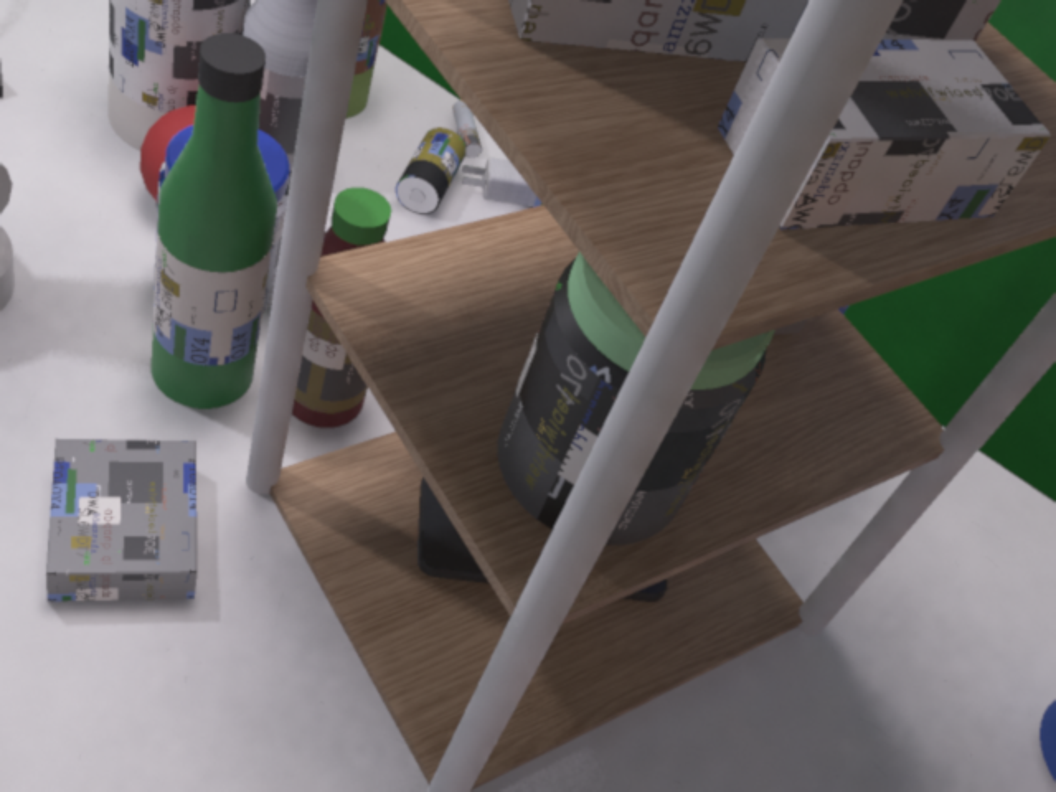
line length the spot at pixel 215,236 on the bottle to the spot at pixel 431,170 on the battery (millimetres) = 267
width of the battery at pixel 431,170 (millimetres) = 31
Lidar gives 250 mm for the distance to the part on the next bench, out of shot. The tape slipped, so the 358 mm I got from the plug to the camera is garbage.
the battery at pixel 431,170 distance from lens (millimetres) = 883
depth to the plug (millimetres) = 913
